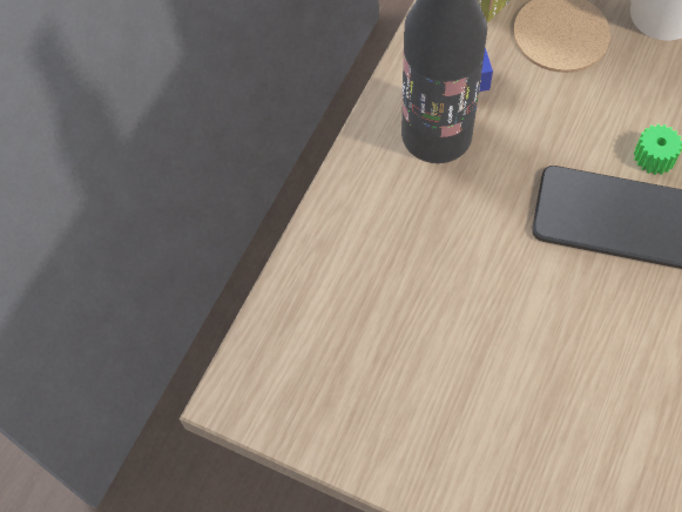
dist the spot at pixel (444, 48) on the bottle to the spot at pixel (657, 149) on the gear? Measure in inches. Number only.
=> 8.6
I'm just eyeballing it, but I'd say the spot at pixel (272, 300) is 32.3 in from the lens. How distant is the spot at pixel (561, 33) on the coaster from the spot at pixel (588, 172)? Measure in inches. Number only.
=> 5.7
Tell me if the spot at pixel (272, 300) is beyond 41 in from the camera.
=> no
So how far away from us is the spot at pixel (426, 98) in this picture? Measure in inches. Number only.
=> 29.4
